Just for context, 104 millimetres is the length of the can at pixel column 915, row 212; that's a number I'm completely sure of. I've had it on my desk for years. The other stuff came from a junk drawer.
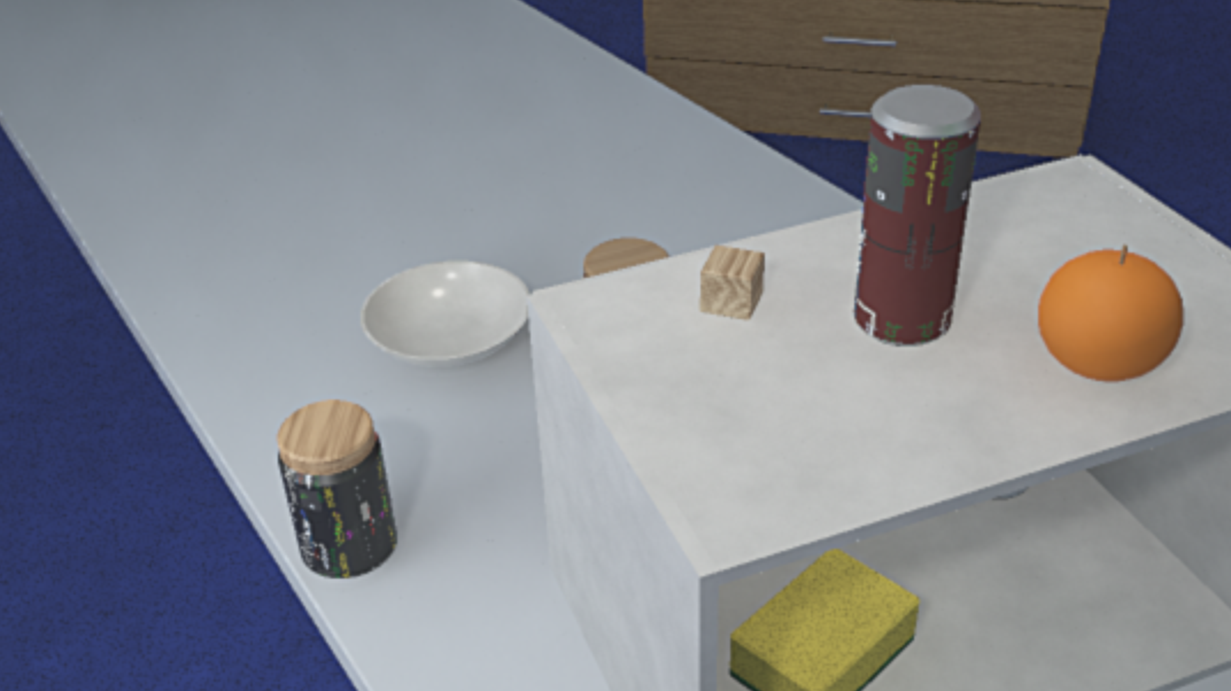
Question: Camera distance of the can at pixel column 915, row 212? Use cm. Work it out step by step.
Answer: Actual size ≈ 10.4 cm, as given
Edges: (904, 346), (928, 85)
Size in the image = √((928 − 904)² + (346 − 85)²) = 262 px
Focal length ≈ 1320 px
Depth = focal length × actual size ÷ size in the image = 1320 × 10.4 ÷ 262 = 52.4 cm
